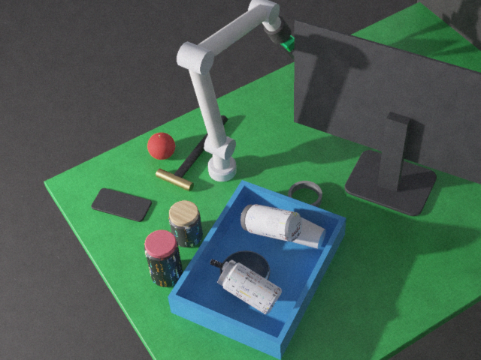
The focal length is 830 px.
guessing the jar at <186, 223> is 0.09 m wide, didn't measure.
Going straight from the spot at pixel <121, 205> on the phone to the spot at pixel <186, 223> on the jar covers 0.26 m.
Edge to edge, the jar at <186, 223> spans 0.08 m.
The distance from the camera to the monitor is 2.07 m.
